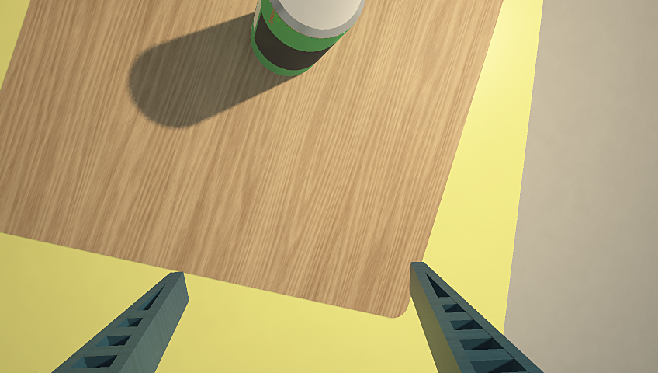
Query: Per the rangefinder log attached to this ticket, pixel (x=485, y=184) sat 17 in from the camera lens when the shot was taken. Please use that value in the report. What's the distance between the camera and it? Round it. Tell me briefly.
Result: That's given as 17 in.
